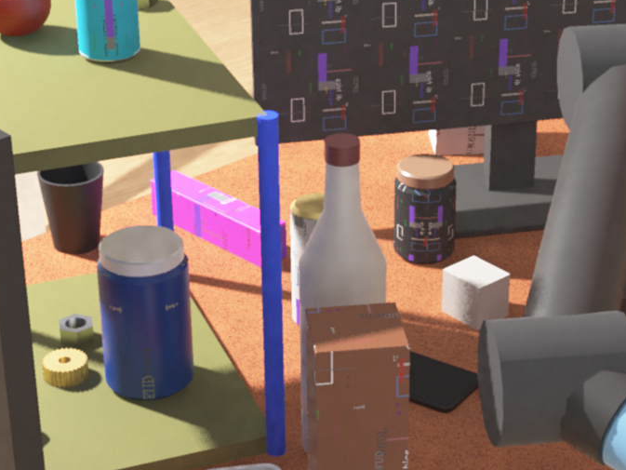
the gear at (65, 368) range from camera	164 centimeters
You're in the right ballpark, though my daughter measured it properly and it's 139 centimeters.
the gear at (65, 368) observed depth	139 centimeters
